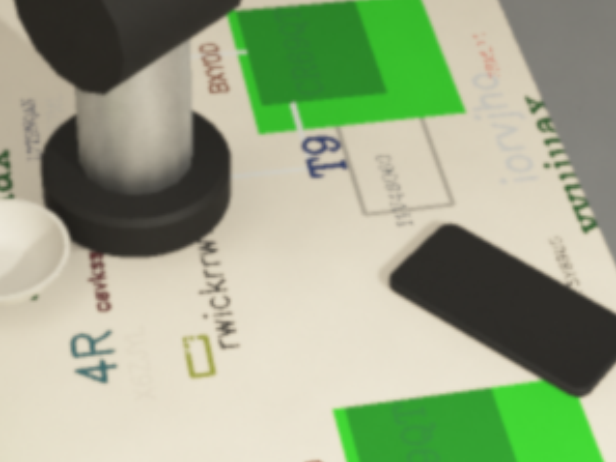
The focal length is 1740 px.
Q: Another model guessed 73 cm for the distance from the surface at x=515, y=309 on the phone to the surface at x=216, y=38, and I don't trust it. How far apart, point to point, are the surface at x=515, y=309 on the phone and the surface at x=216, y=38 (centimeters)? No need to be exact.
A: 33 cm.
